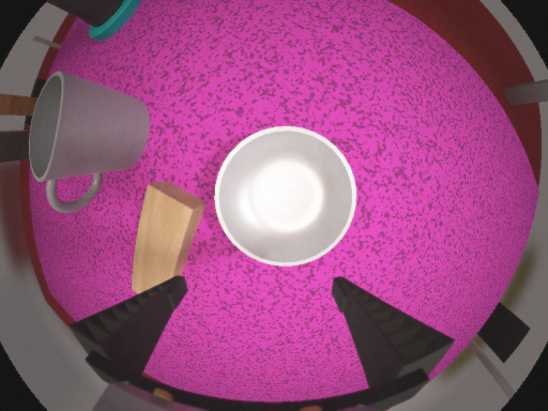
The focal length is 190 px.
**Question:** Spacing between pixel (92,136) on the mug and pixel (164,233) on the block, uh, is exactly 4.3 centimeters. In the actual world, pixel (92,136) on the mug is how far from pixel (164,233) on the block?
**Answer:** 4.3 centimeters

